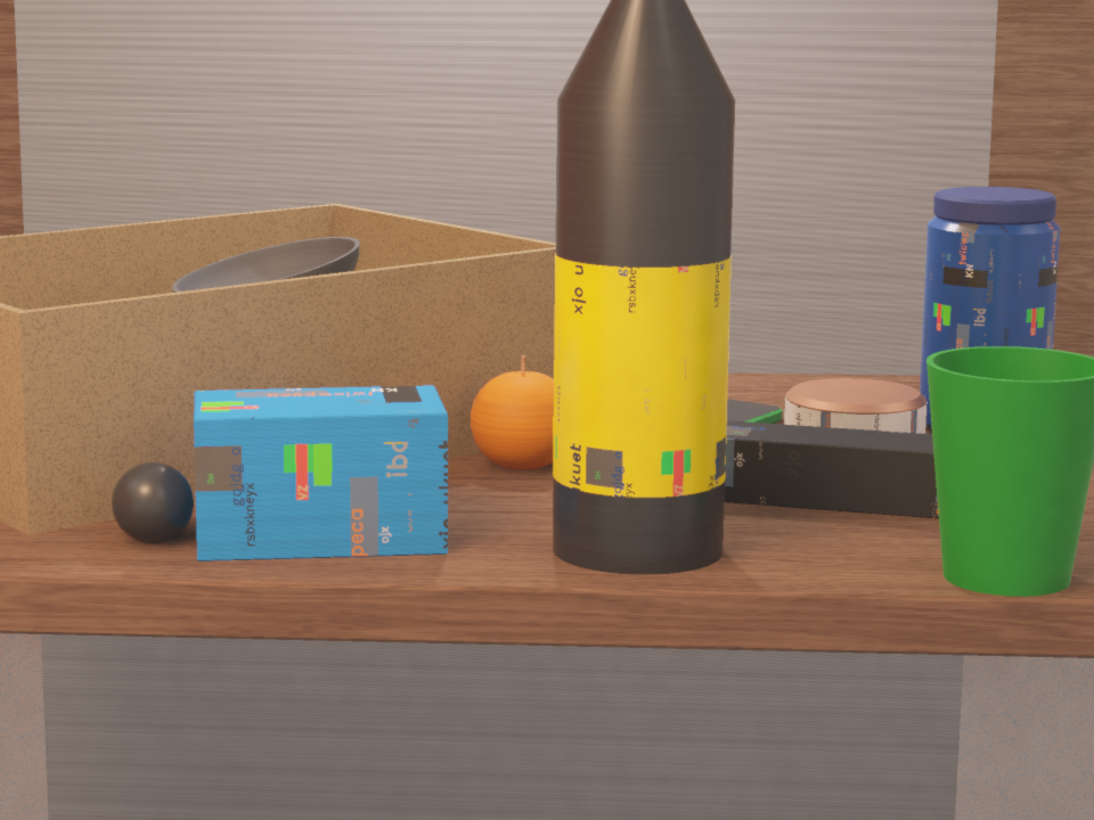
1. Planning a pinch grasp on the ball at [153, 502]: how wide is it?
approximately 0.042 m
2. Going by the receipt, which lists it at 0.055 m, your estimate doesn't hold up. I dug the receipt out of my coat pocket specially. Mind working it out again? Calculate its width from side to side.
0.055 m
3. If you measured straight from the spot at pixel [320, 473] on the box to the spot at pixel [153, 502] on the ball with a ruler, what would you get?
approximately 0.118 m
